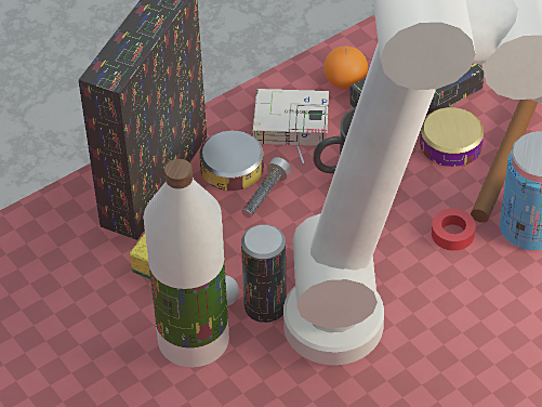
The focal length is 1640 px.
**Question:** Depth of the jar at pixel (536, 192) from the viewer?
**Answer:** Around 2 m.

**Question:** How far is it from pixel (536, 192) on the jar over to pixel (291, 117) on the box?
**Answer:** Around 0.4 m.

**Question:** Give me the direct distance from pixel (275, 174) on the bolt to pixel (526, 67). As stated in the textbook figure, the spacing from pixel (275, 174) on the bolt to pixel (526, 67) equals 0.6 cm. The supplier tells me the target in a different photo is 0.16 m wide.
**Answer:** I think there's been a mix-up: it looks like 0.6 m, not 0.6 cm.

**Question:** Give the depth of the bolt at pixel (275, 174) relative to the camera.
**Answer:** Around 2.2 m.

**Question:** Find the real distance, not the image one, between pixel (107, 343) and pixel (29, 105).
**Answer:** Around 1.5 m.

